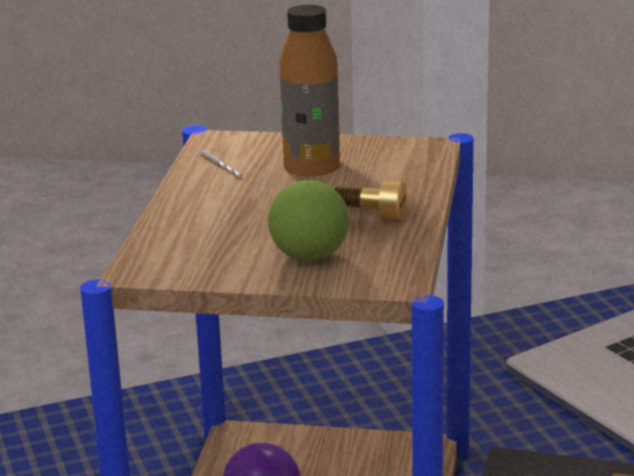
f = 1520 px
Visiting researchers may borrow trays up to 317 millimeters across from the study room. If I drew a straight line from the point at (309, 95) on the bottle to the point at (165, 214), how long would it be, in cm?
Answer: It comes to 14.6 cm.
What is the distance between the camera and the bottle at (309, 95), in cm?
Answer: Maybe 117.6 cm.
